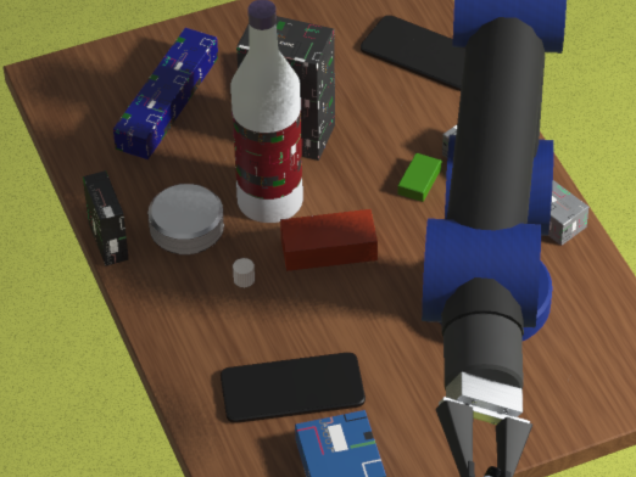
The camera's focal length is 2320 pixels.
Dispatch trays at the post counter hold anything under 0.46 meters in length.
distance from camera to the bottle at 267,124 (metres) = 2.56
